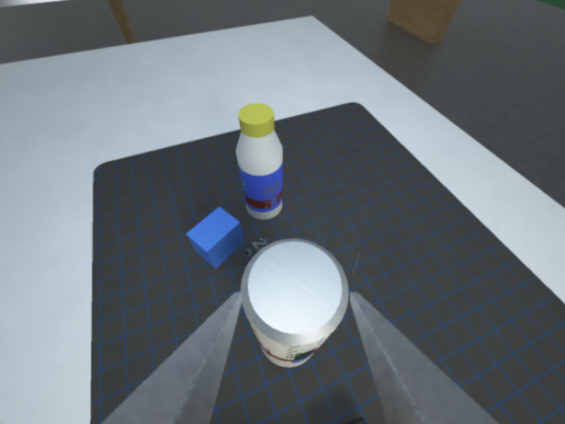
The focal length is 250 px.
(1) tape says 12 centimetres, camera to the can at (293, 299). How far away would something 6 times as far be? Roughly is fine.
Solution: 72 centimetres
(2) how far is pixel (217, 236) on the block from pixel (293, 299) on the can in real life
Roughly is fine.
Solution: 15 centimetres
